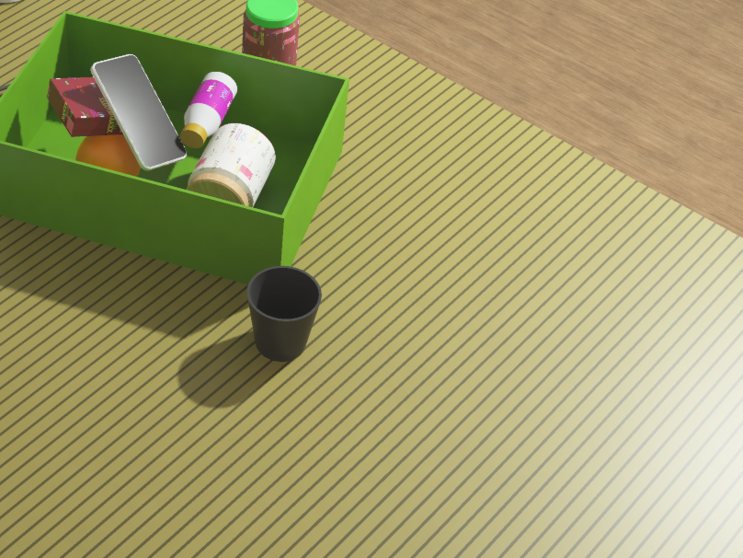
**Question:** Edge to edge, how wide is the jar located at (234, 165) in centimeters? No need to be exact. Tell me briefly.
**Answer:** Approximately 8 centimeters.

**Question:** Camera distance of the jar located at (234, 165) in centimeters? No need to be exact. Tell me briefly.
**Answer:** About 174 centimeters.

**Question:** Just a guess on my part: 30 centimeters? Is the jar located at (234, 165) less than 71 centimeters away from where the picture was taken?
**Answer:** No

